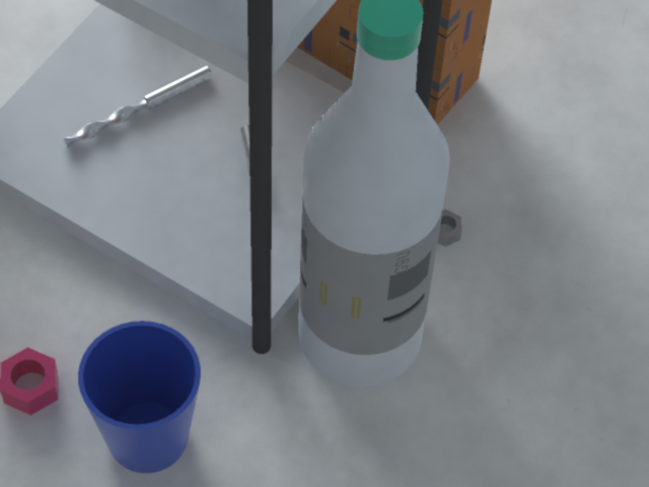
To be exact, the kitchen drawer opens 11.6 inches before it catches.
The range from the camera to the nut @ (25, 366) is 39.6 inches.
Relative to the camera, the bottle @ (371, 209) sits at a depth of 33.7 inches.
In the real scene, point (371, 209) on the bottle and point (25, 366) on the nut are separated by 10.5 inches, point to point.
